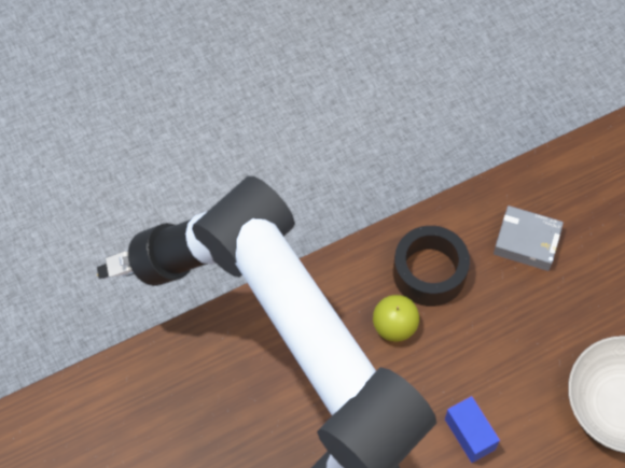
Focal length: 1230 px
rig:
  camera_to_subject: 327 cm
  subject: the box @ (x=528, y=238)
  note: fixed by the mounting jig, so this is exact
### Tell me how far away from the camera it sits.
327 cm, as you mentioned.

